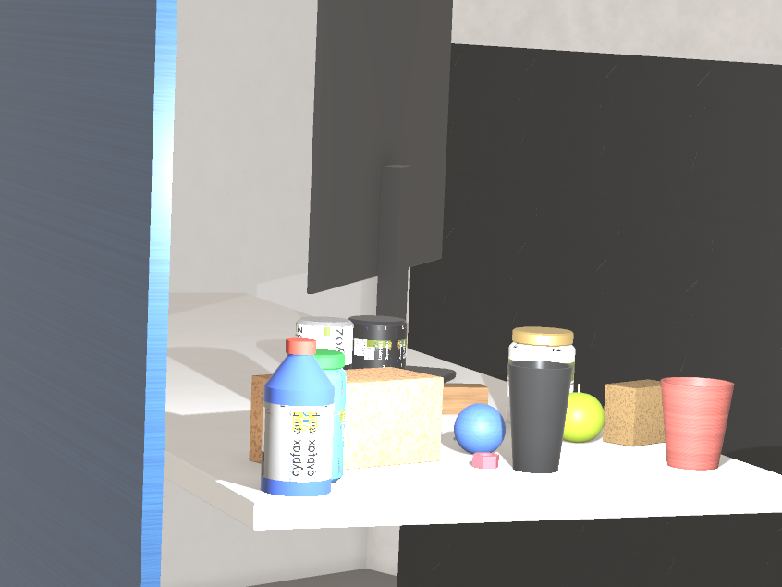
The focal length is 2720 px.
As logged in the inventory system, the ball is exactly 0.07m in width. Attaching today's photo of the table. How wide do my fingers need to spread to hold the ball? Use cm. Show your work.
Physical span = 7.0 cm, as given
No estimate is needed, so the answer is 7.0 cm.
